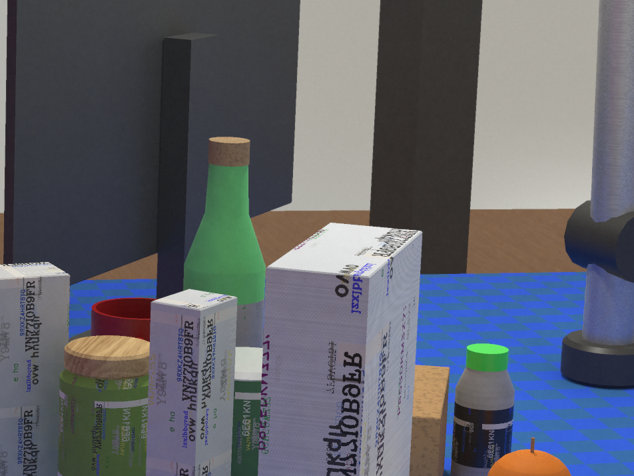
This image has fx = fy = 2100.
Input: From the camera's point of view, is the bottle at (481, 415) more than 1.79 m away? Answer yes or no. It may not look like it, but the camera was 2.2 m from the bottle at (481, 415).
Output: yes
